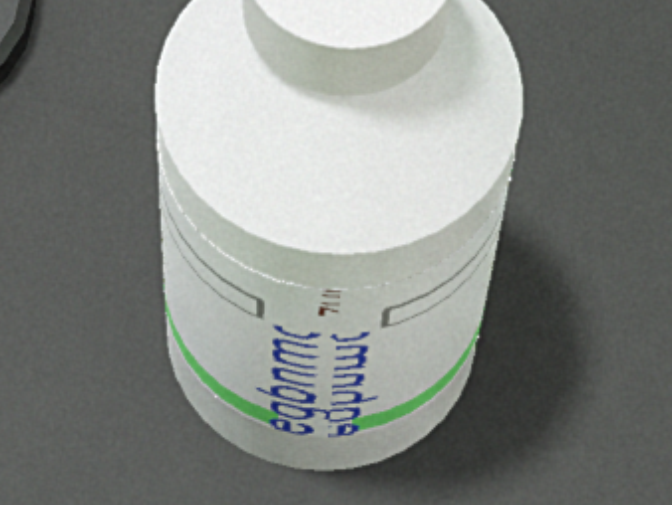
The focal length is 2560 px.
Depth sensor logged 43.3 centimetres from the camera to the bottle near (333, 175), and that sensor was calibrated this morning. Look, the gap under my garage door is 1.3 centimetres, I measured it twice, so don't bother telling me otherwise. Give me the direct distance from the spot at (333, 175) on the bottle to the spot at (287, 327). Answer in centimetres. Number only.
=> 4.5
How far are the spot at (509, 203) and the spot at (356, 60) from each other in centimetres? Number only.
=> 14.7
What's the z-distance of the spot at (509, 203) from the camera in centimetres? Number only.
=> 55.6
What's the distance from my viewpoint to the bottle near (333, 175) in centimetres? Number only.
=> 43.3
